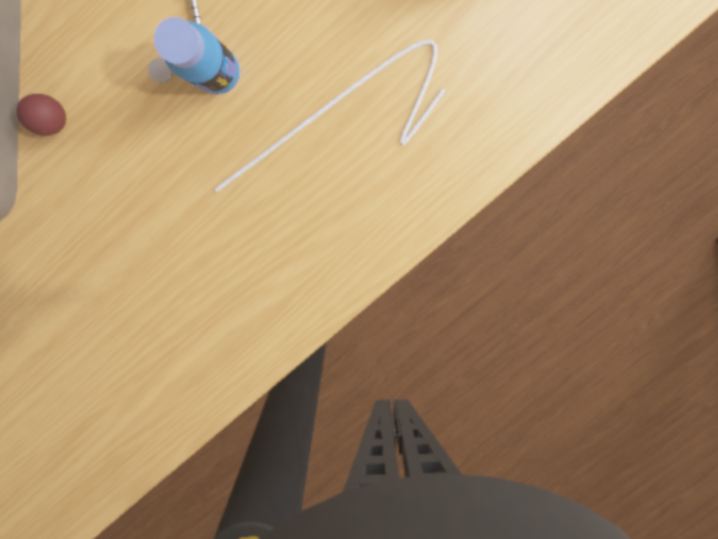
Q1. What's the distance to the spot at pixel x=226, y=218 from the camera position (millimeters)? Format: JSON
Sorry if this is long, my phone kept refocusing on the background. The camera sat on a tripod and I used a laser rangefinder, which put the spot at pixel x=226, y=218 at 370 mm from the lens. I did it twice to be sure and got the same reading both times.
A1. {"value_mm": 370}

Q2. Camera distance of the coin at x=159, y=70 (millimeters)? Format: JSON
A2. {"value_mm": 342}

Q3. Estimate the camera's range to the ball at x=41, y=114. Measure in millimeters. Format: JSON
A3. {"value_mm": 323}

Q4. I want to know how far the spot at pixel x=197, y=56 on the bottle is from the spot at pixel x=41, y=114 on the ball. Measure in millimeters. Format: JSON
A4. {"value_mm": 142}

